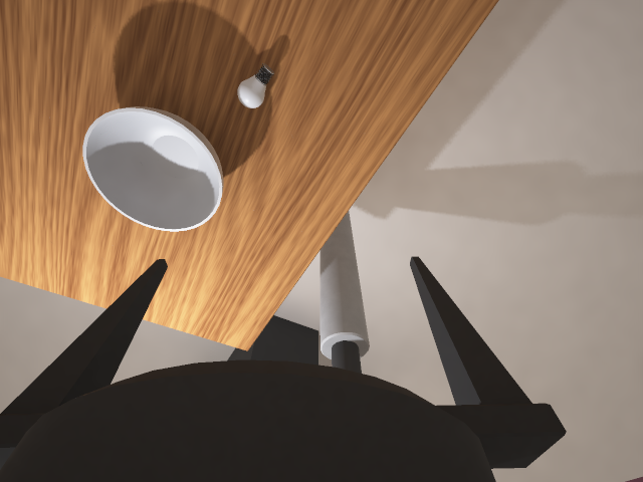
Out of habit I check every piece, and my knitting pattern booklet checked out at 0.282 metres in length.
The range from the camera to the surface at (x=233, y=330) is 0.547 metres.
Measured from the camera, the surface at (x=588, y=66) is 0.849 metres away.
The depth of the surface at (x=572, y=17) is 0.782 metres.
